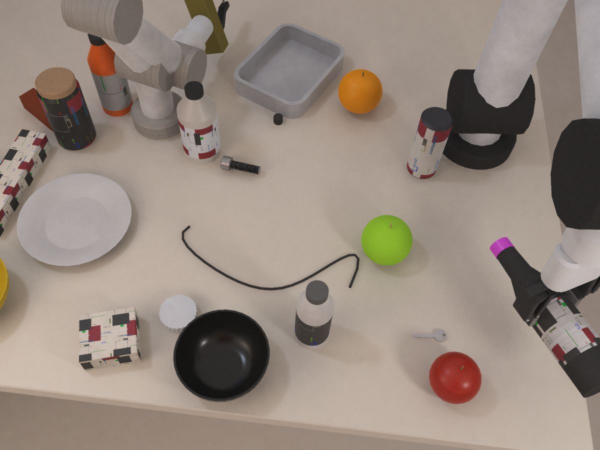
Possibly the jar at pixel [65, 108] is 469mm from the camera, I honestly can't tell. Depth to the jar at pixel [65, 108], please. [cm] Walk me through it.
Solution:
Physical size ≈ 14.7 cm
Opposite edges: (49, 68), (83, 148)
Apparent size = √((83 − 49)² + (148 − 68)²) = 87 px
Focal length ≈ 610 px
Depth = focal length × physical size ÷ apparent size = 610 × 14.7 ÷ 87 = 103.1 cm
